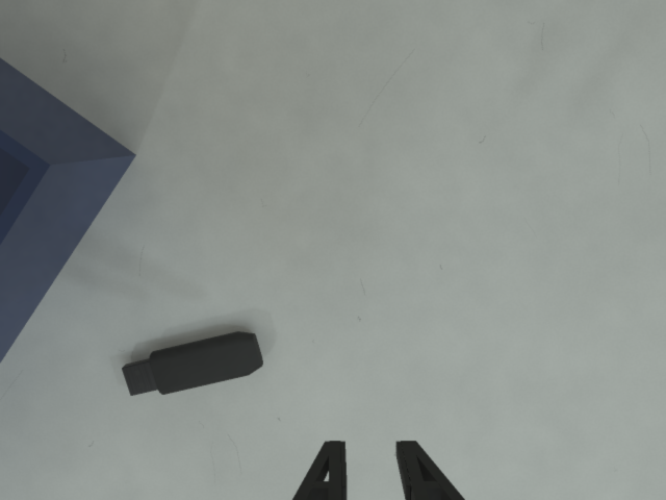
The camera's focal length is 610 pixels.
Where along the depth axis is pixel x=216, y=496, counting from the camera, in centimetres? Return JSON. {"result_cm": 25.2}
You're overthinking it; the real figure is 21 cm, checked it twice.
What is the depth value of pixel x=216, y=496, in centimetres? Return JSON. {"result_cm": 21}
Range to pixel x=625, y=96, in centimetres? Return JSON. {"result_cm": 18.1}
